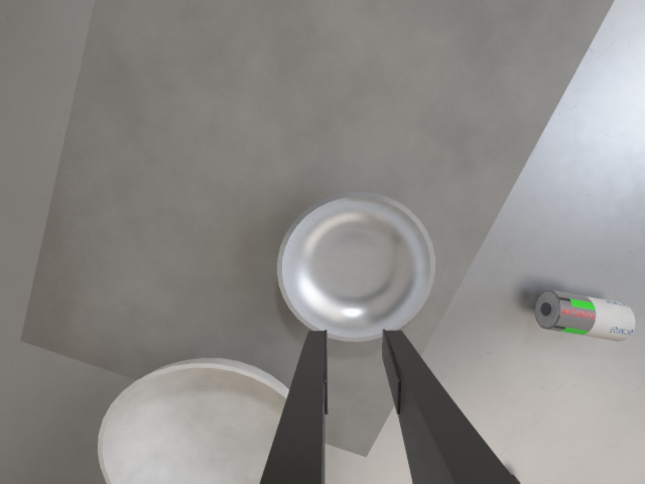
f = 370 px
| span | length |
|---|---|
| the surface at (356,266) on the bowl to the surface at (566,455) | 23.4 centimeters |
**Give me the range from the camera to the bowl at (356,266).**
about 24.4 centimeters

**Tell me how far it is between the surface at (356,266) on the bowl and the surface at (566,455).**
23.4 centimeters

